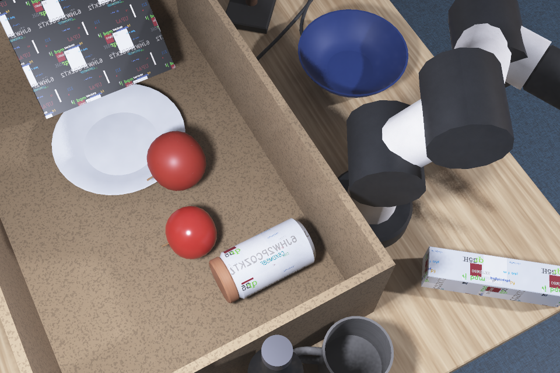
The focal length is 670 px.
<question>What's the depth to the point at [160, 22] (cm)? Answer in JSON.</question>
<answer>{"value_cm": 111.4}</answer>
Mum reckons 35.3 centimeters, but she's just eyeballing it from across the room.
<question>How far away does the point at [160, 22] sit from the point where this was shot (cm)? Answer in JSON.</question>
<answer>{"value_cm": 111.4}</answer>
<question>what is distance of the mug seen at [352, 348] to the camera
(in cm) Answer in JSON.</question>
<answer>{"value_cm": 86.2}</answer>
